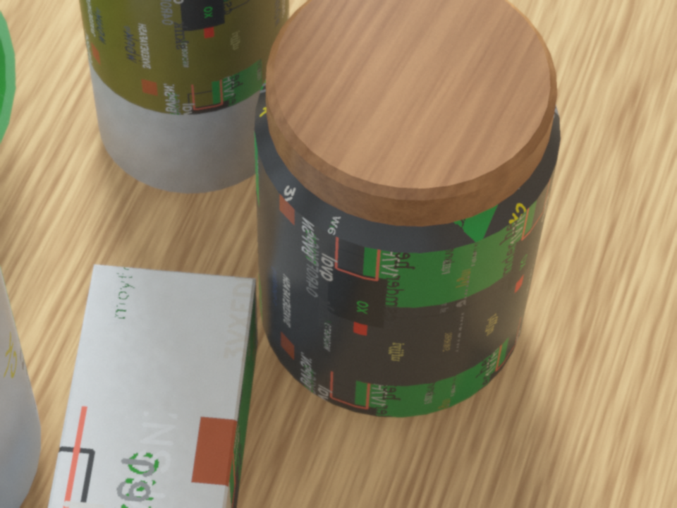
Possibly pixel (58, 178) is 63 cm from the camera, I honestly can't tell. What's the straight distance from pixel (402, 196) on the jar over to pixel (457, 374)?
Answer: 8.8 cm
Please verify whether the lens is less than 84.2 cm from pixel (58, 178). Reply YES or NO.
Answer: YES
